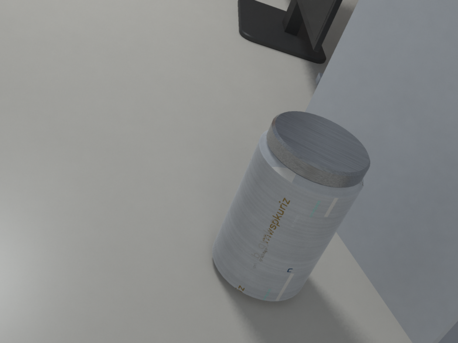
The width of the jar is 8 centimetres.
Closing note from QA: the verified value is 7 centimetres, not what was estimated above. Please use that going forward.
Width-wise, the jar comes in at 7 centimetres.
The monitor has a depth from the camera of 84 centimetres.
